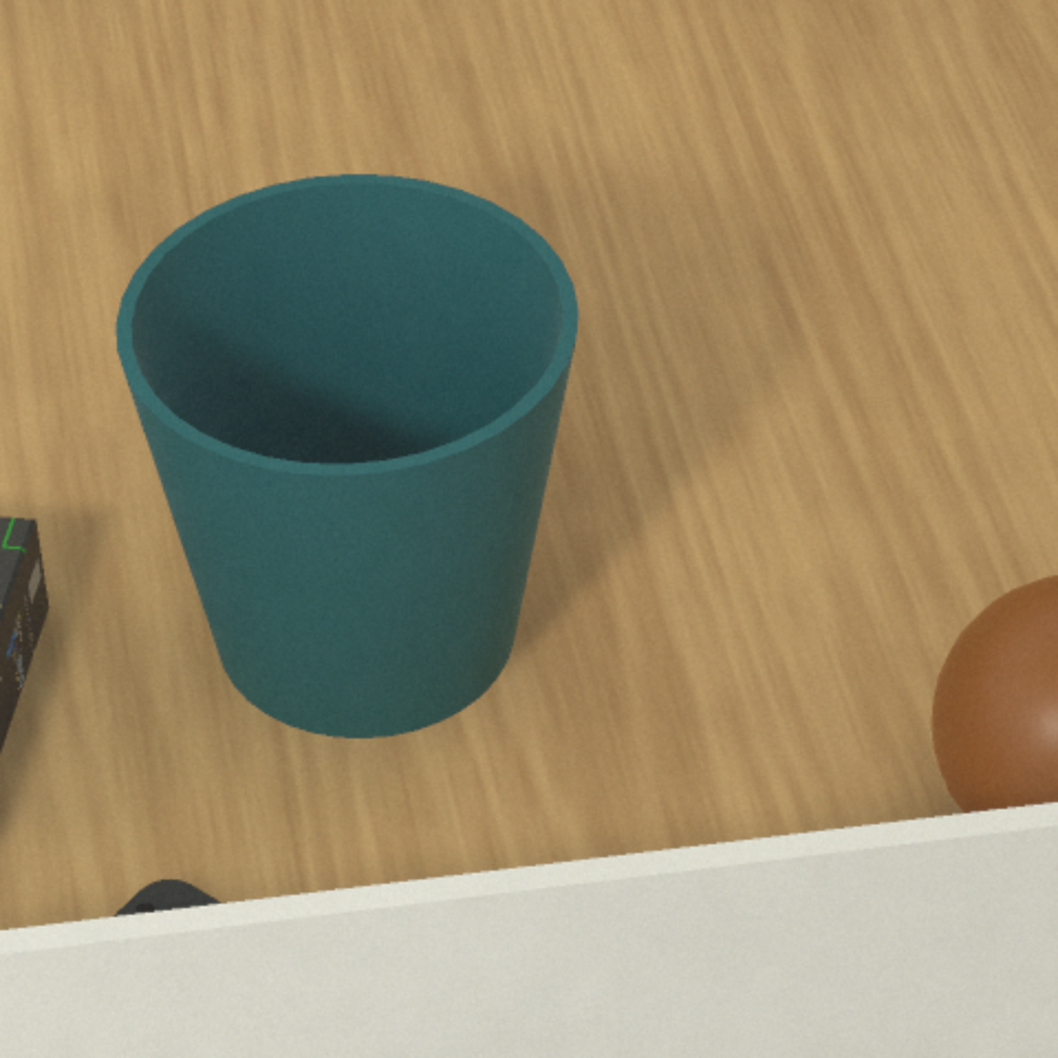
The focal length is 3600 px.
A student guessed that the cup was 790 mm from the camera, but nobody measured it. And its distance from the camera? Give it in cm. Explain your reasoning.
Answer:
Actual size ~ 8.0 cm
Edge pixels: (173, 514), (564, 384)
Size in the image = sqrt((564 - 173)**2 + (514 - 384)**2) = 412 px
Distance from the camera = focal length * actual size / size in the image = 3600 * 8.0 / 412 = 69.9 cm
